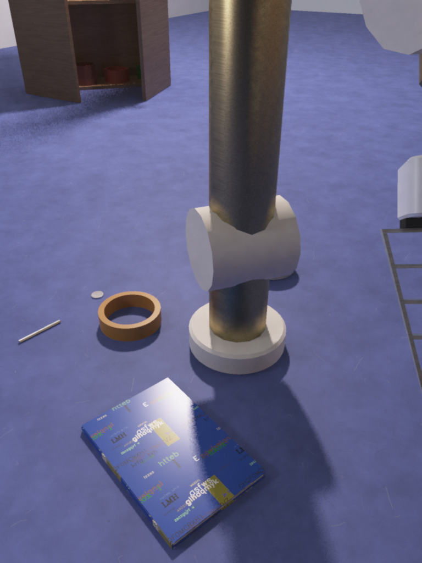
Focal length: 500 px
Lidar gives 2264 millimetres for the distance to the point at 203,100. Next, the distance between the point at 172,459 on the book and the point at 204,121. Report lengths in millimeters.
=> 1583 millimetres.
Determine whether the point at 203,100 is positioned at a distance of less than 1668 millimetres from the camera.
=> No.
